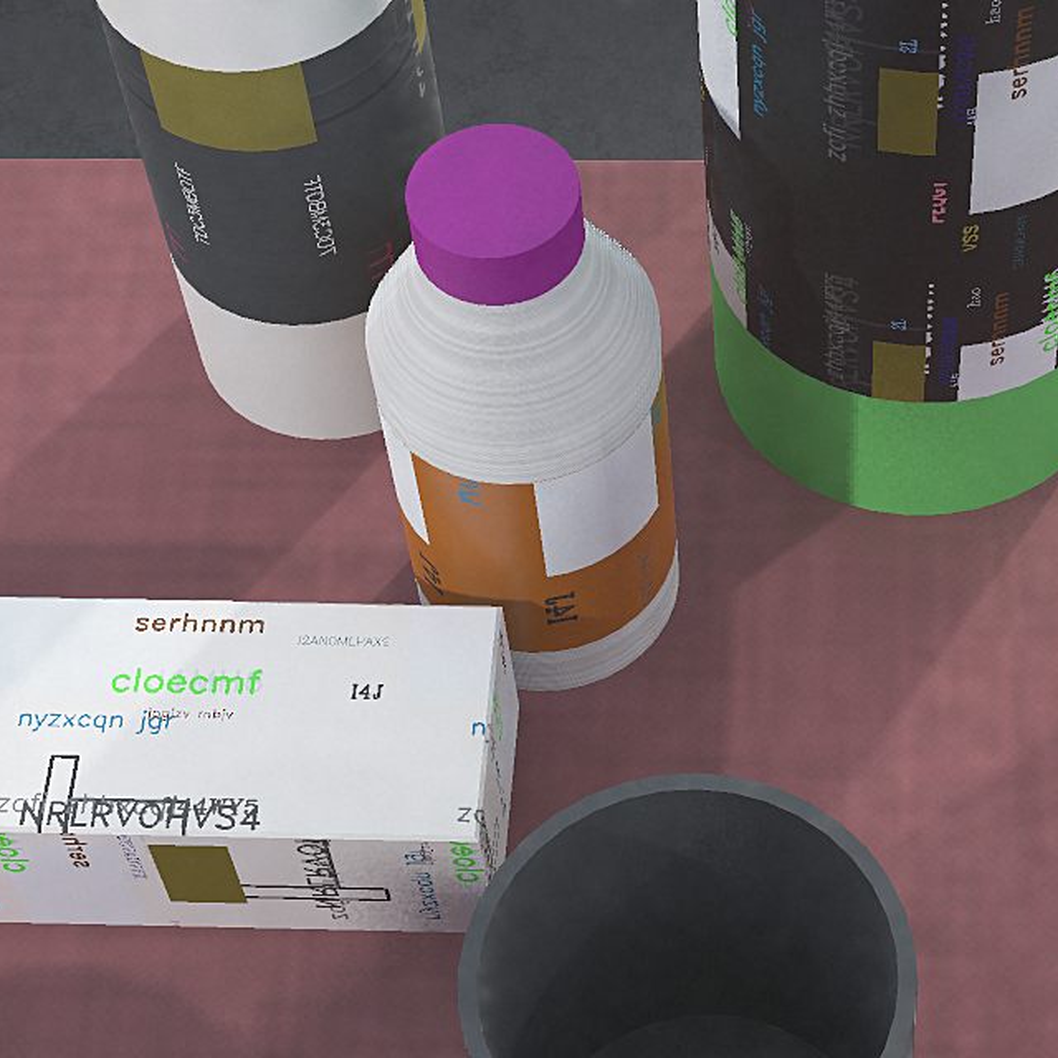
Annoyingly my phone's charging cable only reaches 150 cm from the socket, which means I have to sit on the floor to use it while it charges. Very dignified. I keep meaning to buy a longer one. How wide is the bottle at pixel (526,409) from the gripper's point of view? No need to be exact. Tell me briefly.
Around 5 cm, I'd say.
